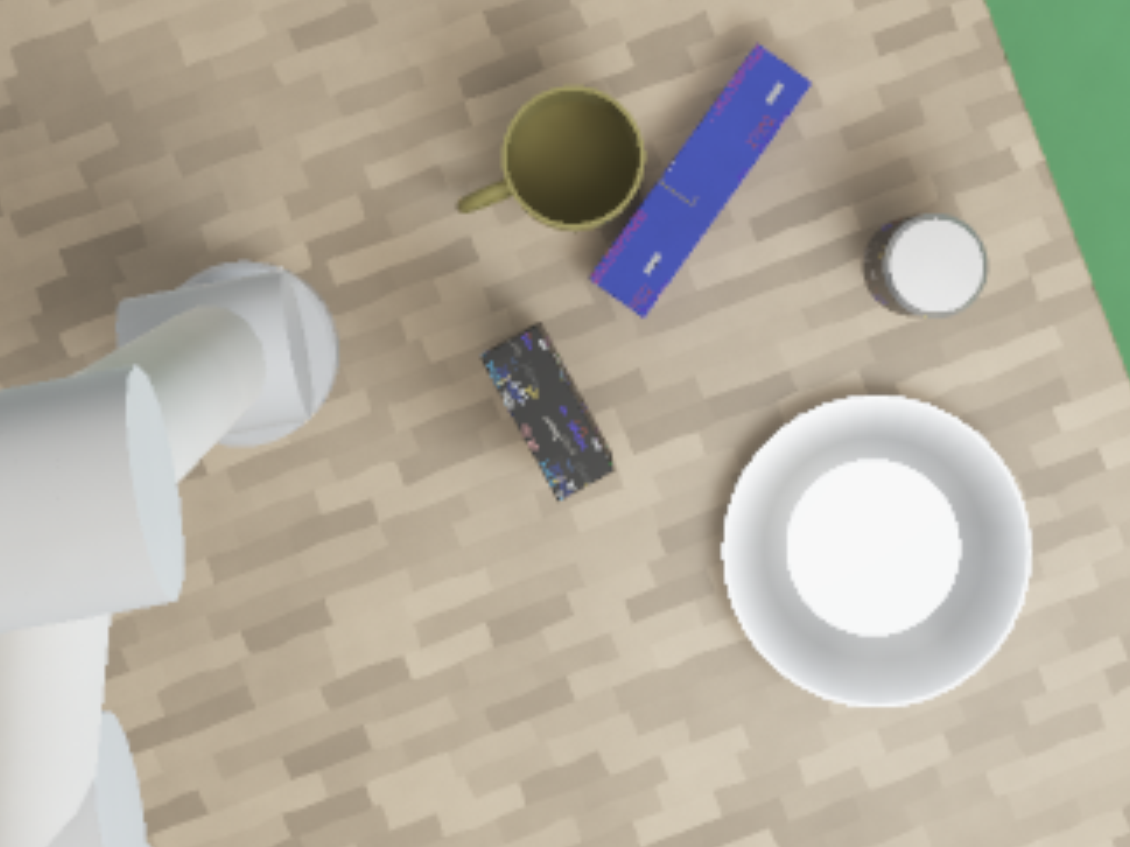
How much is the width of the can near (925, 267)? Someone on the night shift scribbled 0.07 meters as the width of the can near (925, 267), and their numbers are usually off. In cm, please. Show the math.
Distance ~ 153.6 cm
Edges: (865, 266), (984, 266)
Size in pixels = 984 - 865 = 119 px
Focal length ~ 2440 px
Actual size = distance * size in pixels / focal length = 153.6 * 119 / 2440 = 7.5 cm
